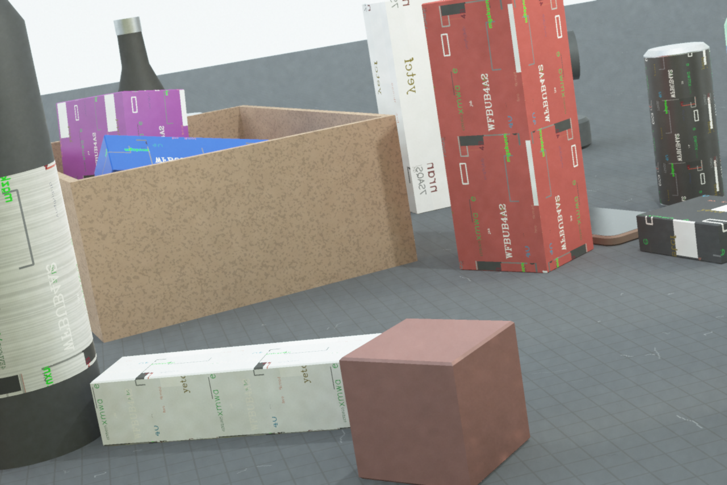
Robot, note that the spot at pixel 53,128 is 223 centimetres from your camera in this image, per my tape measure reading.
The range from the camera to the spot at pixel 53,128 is 223 centimetres.
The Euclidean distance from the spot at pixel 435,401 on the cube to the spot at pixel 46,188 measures 18 centimetres.
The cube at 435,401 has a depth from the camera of 37 centimetres.
